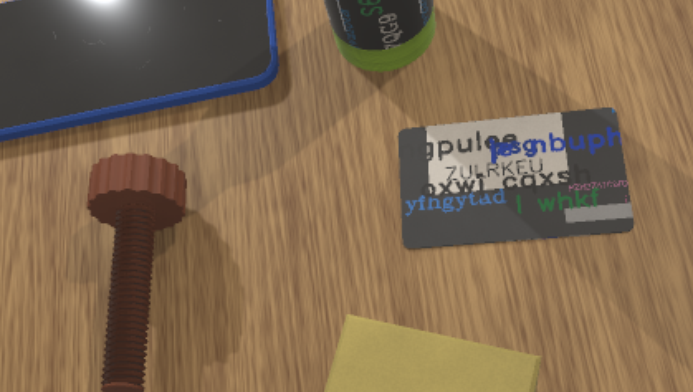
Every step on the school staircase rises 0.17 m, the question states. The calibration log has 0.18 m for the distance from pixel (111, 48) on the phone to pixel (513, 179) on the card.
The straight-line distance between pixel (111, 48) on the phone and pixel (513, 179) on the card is 0.18 m.
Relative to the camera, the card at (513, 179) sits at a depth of 0.31 m.
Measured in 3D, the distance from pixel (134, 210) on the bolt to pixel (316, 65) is 0.1 m.
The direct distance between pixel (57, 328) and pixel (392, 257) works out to 0.13 m.
